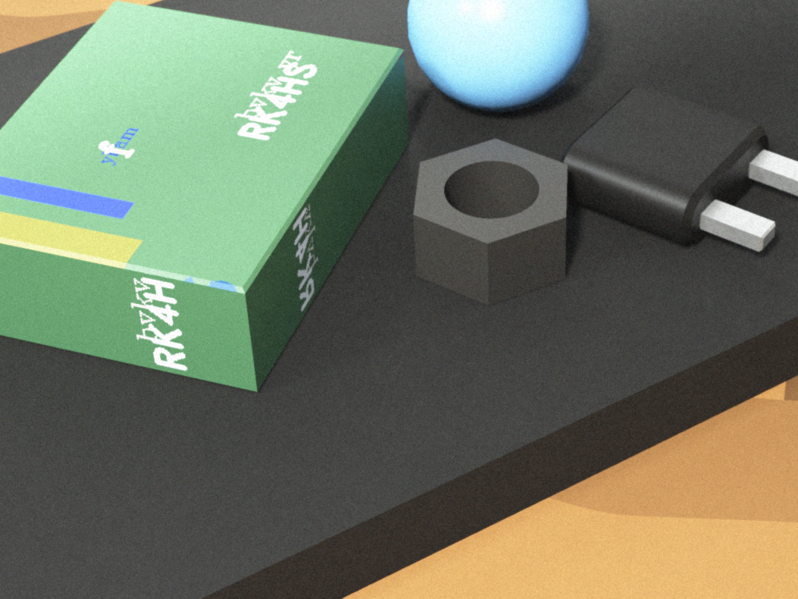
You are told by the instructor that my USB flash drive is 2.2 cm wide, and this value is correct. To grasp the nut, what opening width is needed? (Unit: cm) 3.2 cm
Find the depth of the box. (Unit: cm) Maybe 39.7 cm.
